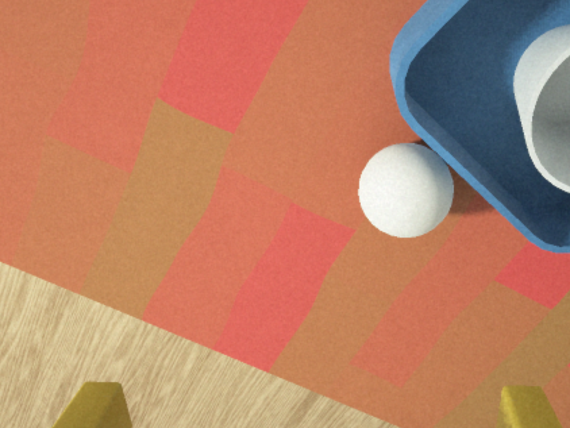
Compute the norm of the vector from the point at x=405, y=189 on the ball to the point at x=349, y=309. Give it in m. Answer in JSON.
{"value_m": 0.15}

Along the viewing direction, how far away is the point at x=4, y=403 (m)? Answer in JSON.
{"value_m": 1.706}

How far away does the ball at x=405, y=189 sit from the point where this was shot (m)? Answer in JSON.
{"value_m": 0.31}

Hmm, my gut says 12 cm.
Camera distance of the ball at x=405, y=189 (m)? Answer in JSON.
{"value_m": 0.31}

